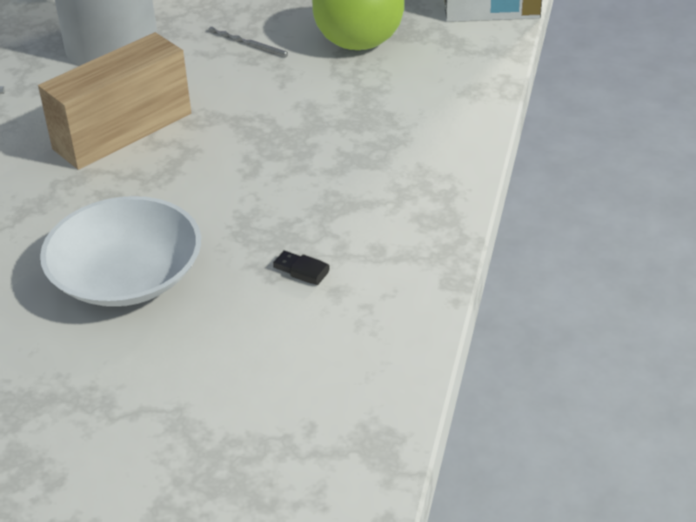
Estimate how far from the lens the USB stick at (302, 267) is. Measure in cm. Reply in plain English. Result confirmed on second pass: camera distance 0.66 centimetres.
Roughly 70 centimetres. The 0.66 centimetres figure must have the wrong number or unit.
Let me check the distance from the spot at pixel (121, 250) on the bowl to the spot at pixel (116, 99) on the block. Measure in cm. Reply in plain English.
They're about 11.1 centimetres apart.
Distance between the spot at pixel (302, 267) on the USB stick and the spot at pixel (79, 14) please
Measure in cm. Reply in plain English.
Around 27 centimetres, point to point.
